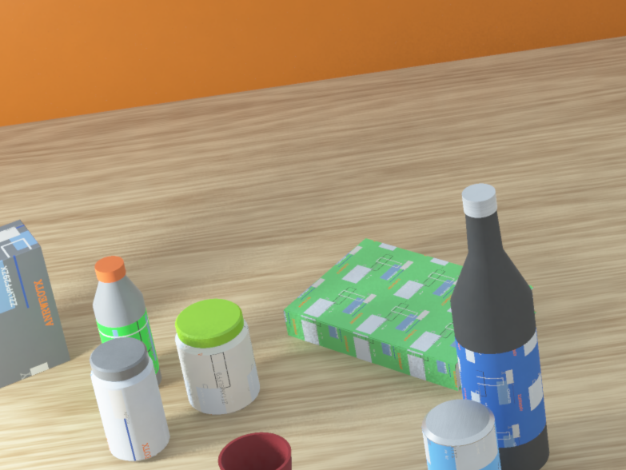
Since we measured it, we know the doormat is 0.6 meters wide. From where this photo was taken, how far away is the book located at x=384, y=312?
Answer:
I'd say 2.16 meters.
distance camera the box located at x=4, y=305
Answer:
The camera is 2.16 meters from the box located at x=4, y=305.
